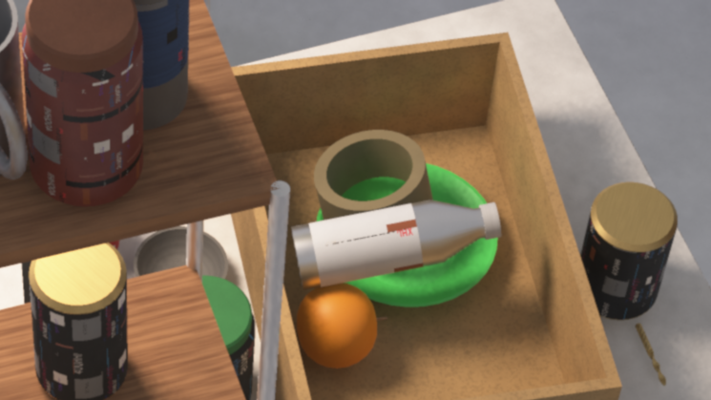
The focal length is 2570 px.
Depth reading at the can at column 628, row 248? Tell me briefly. It's about 7.1 feet away.
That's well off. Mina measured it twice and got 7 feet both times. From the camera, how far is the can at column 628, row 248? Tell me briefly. You said it's 7 feet.
